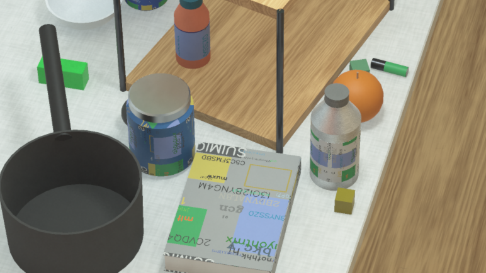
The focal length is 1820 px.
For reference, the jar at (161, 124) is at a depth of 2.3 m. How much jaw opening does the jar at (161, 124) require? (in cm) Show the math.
Depth ~ 230.0 cm (as stated)
Endpoints: (128, 127), (194, 122)
Apparent size = sqrt((194 - 128)**2 + (127 - 122)**2) = 66 px
Actual size = depth * apparent size / focal length = 230.0 * 66 / 1820 = 8.3 cm
